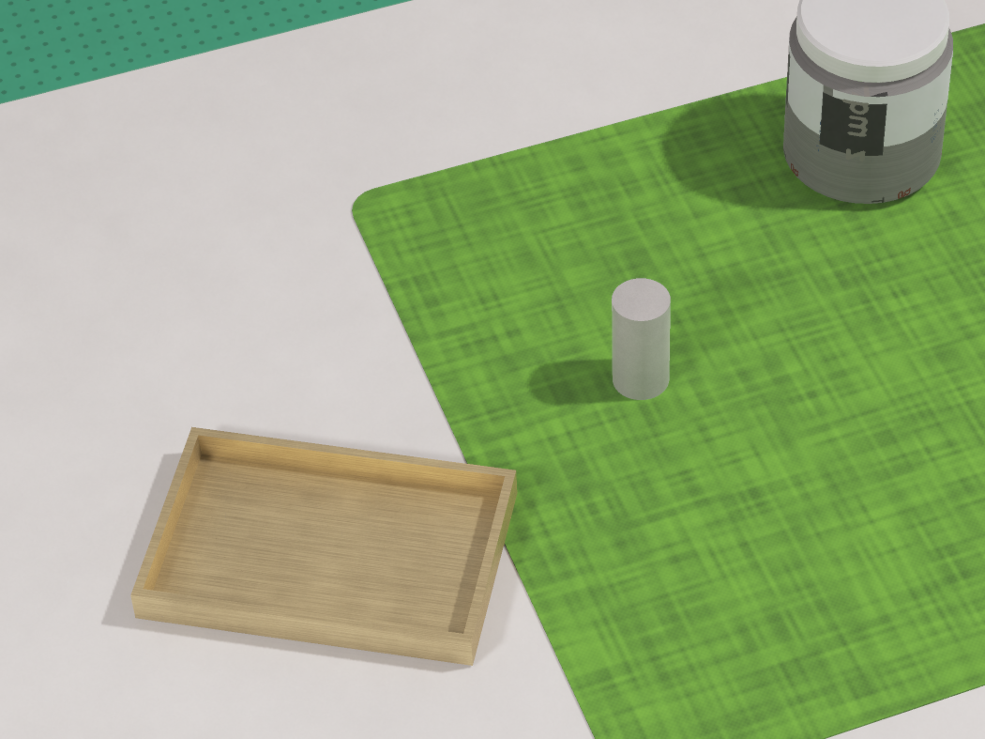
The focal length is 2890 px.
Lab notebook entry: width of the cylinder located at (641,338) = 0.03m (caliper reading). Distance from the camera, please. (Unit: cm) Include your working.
Real size = 3.0 cm (your figure)
Edges: (612, 338), (669, 338)
Apparent size = 669 − 612 = 57 px
Distance from the camera = focal length × real size / apparent size = 2890 × 3.0 / 57 = 152.1 cm
